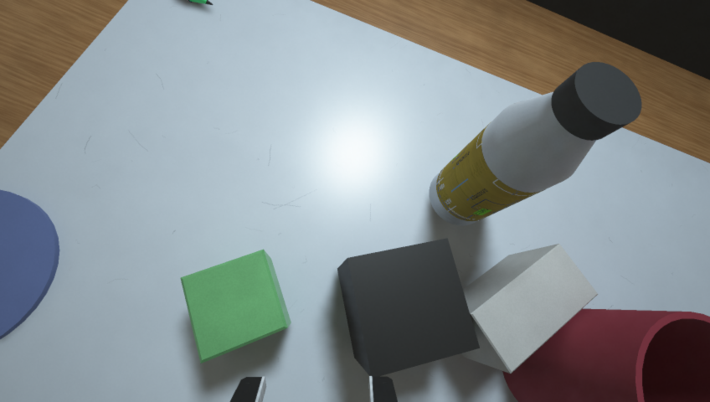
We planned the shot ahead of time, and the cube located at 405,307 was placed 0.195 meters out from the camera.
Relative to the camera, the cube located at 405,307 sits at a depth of 0.195 meters.
